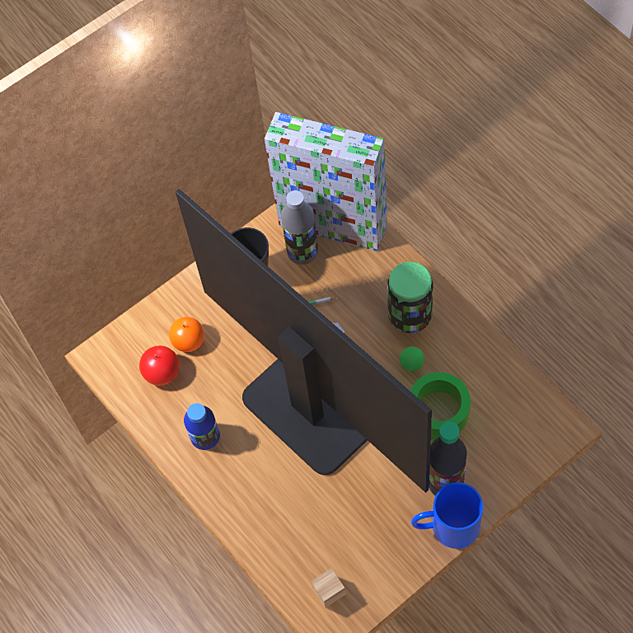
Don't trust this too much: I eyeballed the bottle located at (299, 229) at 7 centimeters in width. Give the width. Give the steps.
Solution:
Depth ≈ 236.6 cm
Opposite edges: (282, 229), (315, 225)
Span in pixels = √((315 - 282)² + (229 - 225)²) = 33 px
Focal length ≈ 1350 px
True span = depth × span in pixels / focal length = 236.6 × 33 / 1350 = 5.8 cm
